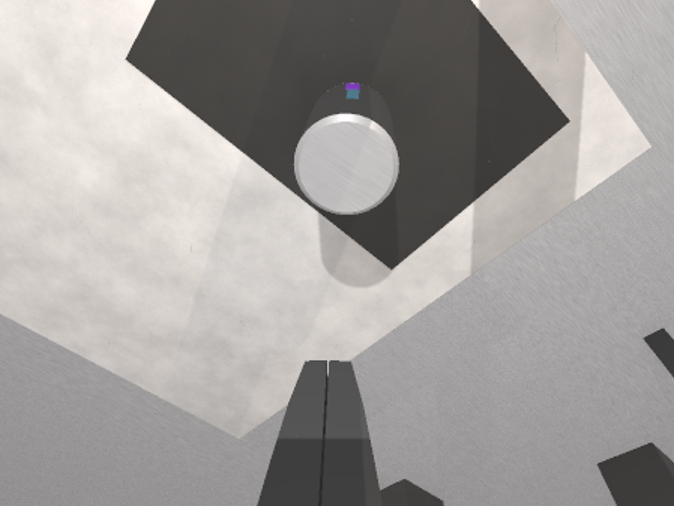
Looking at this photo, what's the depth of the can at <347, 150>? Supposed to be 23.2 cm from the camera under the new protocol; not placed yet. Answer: roughly 28 cm
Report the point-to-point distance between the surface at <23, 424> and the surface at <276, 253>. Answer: roughly 256.9 cm
